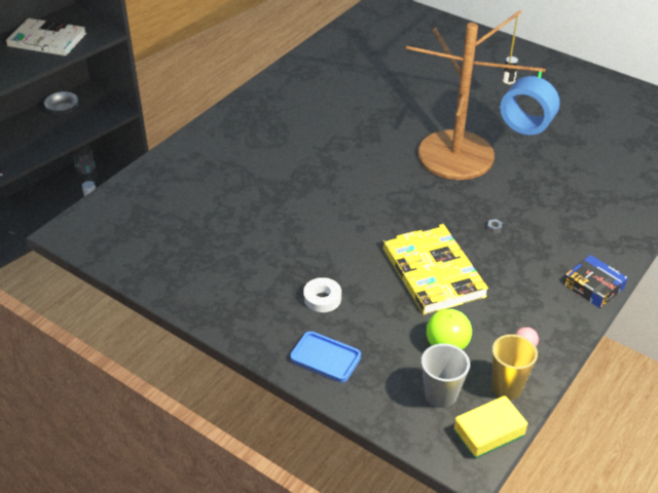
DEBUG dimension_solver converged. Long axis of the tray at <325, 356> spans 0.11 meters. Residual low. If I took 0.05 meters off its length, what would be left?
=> 0.06 meters
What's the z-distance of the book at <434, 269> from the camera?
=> 1.75 meters
